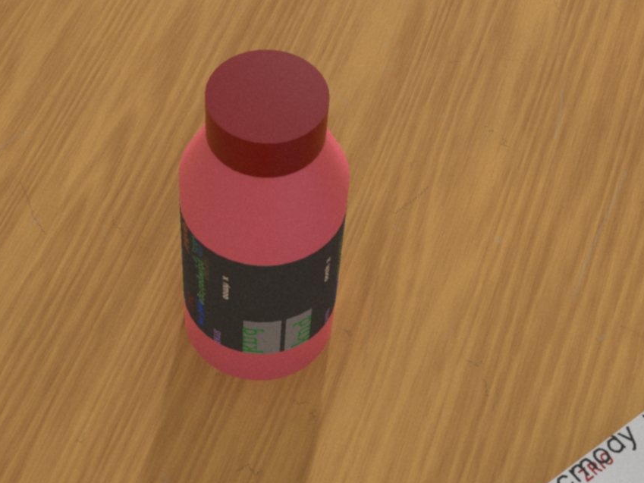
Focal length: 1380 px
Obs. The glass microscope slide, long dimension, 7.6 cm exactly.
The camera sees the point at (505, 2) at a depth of 49.2 cm.
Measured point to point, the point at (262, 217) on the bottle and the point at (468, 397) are 9.7 cm apart.
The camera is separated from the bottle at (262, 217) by 33.8 cm.
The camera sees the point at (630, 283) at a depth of 42.4 cm.
